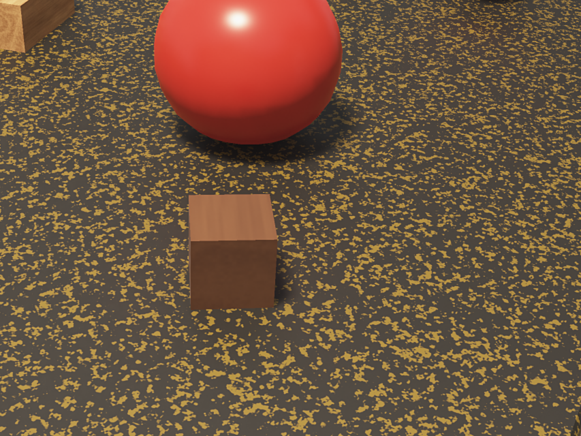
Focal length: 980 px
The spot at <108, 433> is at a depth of 29 centimeters.
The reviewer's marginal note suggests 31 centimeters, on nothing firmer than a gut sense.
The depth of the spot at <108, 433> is 29 centimeters.
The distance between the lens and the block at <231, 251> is 33 centimeters.
